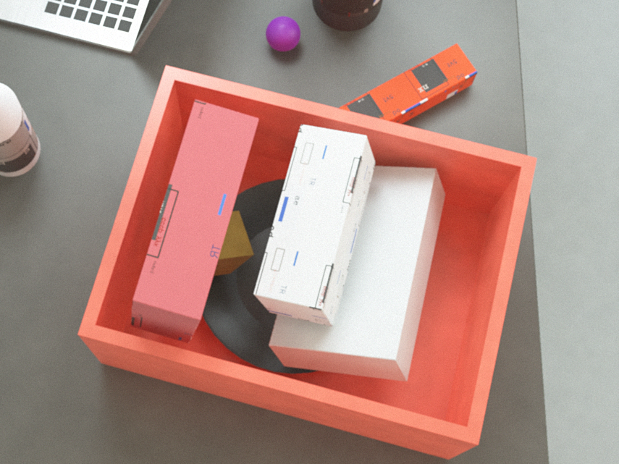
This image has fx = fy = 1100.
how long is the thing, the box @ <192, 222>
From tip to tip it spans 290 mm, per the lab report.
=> 290 mm.
